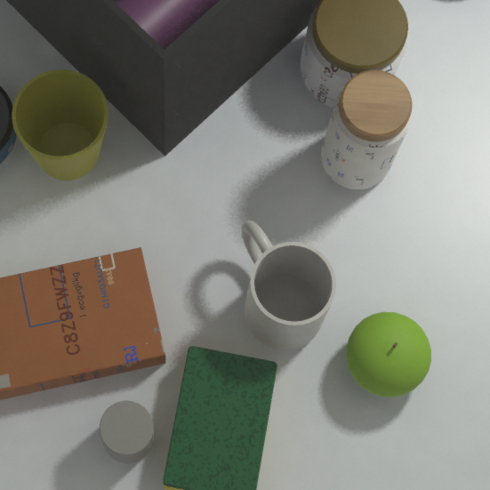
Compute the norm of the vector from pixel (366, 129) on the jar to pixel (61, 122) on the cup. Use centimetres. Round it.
In the real scene, pixel (366, 129) on the jar and pixel (61, 122) on the cup are separated by 28 centimeters, point to point.
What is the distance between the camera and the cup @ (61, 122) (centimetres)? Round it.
The camera depth at the cup @ (61, 122) is 129 centimeters.
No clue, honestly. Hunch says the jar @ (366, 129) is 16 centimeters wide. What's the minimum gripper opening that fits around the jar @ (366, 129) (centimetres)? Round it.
The true width of the jar @ (366, 129) is 6 centimeters.
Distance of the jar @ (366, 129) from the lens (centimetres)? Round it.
The jar @ (366, 129) is at a depth of 115 centimeters.
